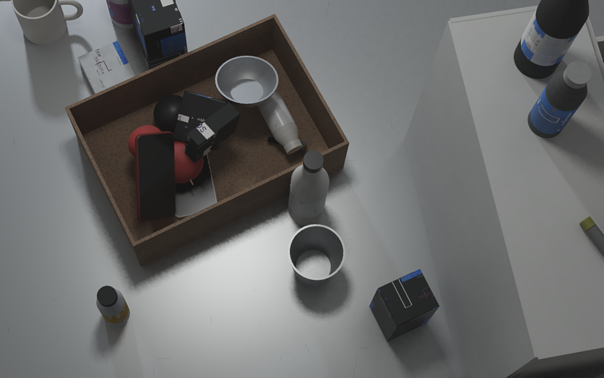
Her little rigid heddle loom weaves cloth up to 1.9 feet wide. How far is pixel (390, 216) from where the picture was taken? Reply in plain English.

5.8 feet, roughly.

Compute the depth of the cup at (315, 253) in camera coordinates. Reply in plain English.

It's 5.7 feet away.

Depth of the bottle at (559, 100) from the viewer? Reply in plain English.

About 4.2 feet from the camera.

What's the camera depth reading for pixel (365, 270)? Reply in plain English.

It's 5.7 feet away.

